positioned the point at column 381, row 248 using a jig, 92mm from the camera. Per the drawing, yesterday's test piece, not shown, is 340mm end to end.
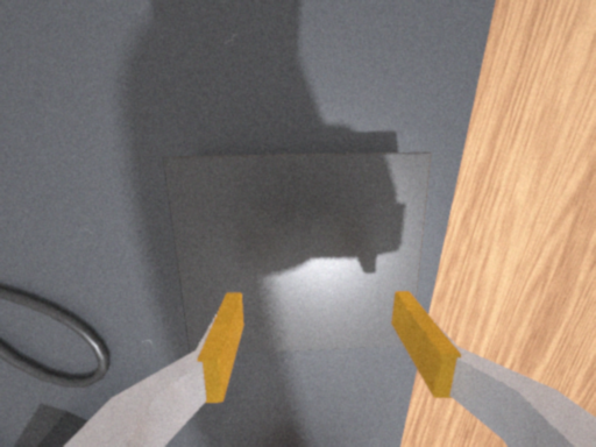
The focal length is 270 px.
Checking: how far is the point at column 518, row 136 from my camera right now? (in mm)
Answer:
112mm.
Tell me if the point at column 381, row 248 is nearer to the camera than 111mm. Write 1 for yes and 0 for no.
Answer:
1
